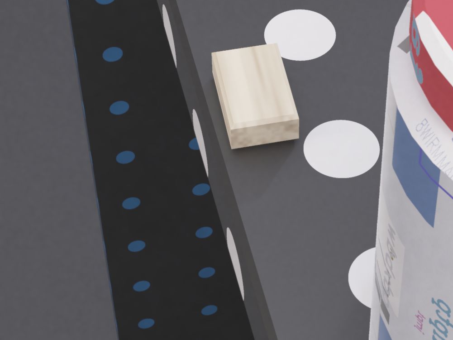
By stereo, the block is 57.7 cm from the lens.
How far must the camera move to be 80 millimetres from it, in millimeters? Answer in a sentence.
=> That comes to 497 millimetres.
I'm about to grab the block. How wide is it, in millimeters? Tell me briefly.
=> 27 millimetres wide.
